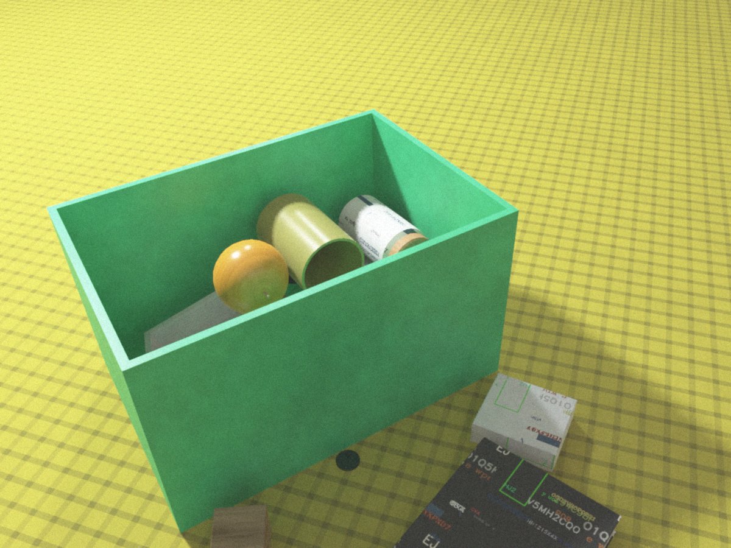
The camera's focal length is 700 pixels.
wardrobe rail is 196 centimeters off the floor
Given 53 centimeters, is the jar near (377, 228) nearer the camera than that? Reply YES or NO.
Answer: NO
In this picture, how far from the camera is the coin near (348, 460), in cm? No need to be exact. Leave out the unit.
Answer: 71
